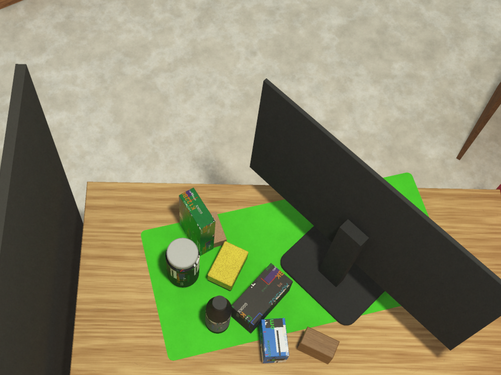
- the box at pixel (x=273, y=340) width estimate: 0.2 feet.
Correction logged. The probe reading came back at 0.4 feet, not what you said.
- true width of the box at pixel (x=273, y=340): 0.4 feet.
